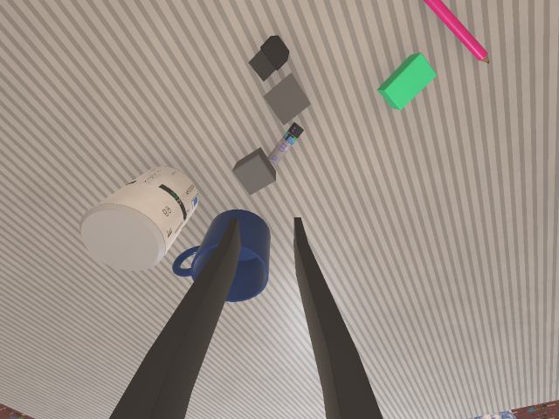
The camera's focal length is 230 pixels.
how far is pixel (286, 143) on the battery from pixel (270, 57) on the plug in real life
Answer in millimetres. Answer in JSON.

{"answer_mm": 83}

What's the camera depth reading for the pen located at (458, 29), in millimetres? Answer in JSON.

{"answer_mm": 219}

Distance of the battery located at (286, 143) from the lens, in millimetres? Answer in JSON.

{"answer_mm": 262}

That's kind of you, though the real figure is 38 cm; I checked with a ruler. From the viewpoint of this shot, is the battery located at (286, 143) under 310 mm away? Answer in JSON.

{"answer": false}

